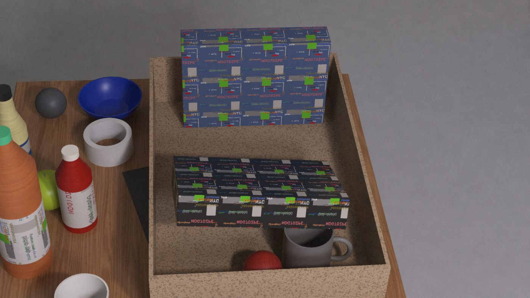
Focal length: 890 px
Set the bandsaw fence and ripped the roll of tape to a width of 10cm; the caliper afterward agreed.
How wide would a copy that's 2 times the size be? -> 20cm
